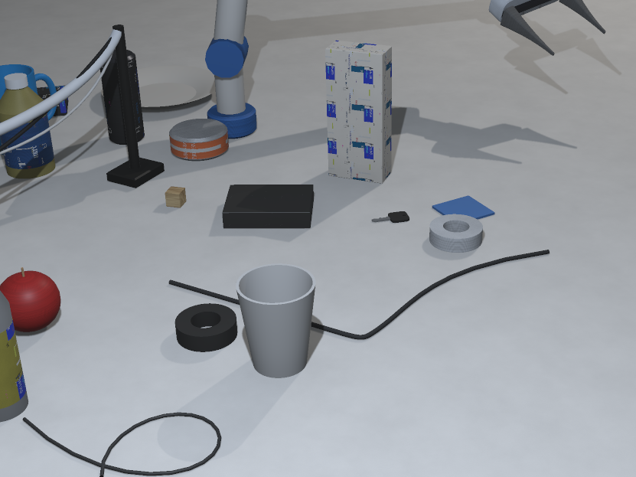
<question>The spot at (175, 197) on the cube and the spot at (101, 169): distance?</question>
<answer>0.18 m</answer>
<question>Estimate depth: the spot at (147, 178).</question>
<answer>1.45 m</answer>
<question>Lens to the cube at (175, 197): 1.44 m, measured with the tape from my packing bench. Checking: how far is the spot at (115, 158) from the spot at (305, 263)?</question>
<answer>0.45 m</answer>
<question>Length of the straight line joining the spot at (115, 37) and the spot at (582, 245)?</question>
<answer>0.68 m</answer>
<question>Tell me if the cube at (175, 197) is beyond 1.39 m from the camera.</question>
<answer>yes</answer>
